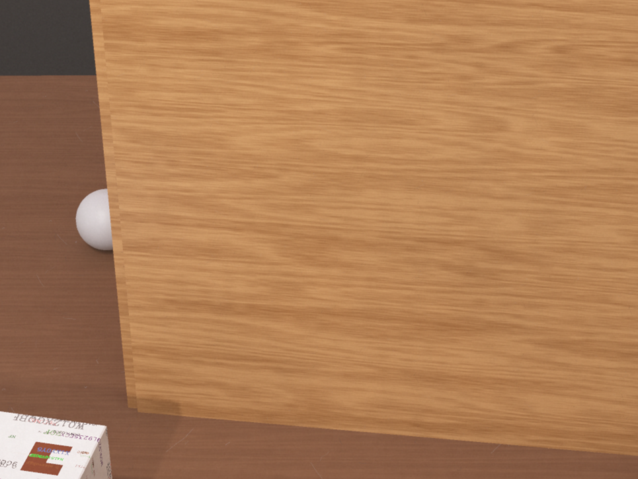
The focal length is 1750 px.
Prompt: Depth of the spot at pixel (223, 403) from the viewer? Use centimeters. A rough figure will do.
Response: 107 centimetres.

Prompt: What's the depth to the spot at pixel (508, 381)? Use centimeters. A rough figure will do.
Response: 102 centimetres.

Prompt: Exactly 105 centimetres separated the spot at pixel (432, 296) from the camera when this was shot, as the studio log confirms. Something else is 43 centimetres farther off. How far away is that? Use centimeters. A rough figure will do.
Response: 148 centimetres.

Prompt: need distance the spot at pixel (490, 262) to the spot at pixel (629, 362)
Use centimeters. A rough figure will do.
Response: 11 centimetres.

